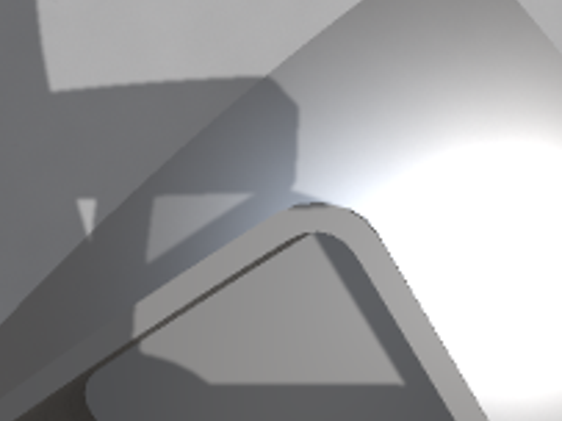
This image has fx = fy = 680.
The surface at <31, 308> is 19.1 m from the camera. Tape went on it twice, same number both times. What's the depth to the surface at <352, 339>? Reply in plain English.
17.6 cm.
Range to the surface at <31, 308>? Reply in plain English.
19.1 m can't be right. It looks like about 19.1 cm.
